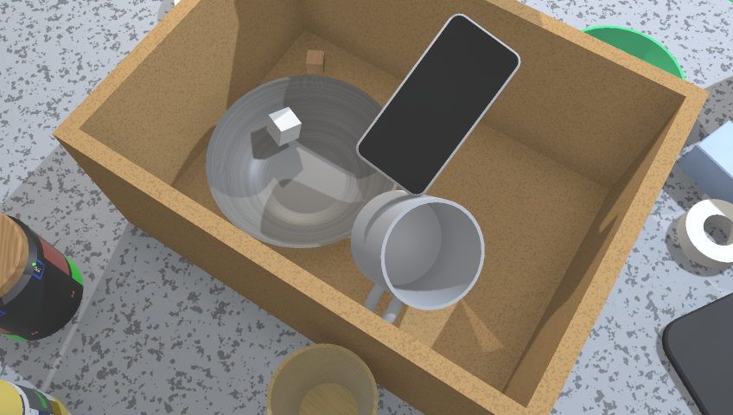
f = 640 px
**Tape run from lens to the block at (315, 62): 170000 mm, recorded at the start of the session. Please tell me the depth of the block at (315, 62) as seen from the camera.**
Roughly 683 mm. The 170000 mm figure must have the wrong number or unit.

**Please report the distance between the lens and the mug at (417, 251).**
Close to 585 mm.

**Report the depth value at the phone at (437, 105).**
I'd say 510 mm.

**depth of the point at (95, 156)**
Around 467 mm.

